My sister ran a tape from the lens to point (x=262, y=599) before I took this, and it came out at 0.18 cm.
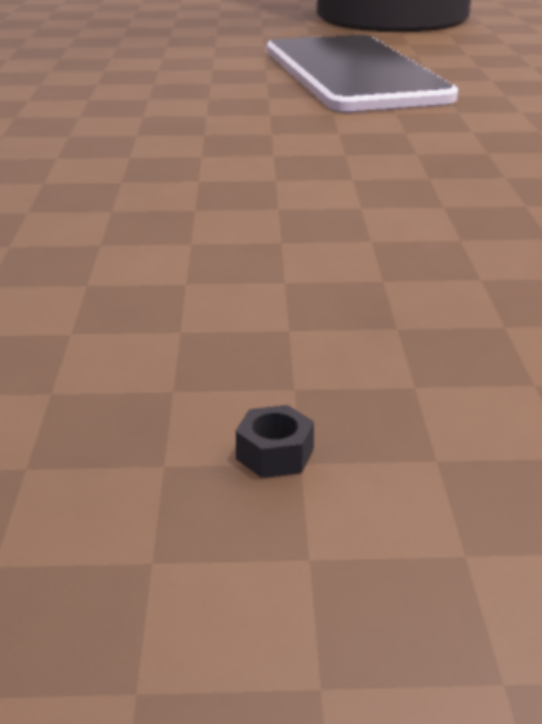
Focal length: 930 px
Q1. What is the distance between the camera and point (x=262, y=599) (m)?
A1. Roughly 0.18 metres. The 0.18 cm figure must have the wrong number or unit.

